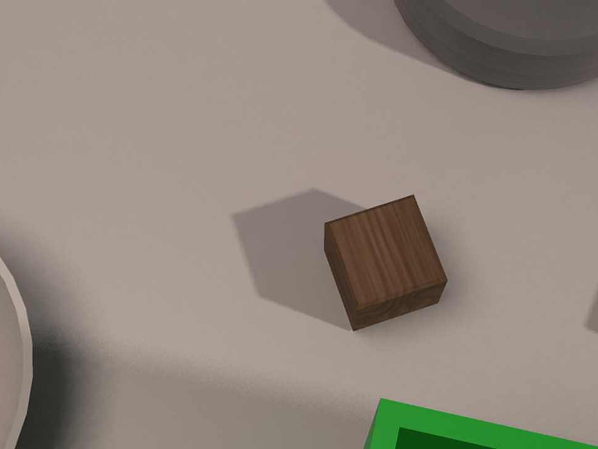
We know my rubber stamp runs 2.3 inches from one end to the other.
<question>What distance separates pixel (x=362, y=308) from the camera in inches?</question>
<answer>13.5</answer>
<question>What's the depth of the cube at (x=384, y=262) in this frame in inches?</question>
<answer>13.6</answer>
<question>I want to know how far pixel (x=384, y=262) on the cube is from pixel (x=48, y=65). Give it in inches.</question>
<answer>6.2</answer>
